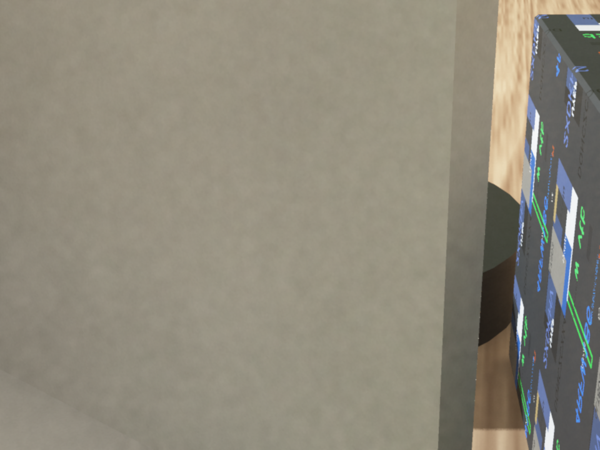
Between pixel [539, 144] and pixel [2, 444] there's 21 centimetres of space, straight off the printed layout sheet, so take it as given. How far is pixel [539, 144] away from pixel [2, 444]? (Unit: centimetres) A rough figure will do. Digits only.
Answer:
21
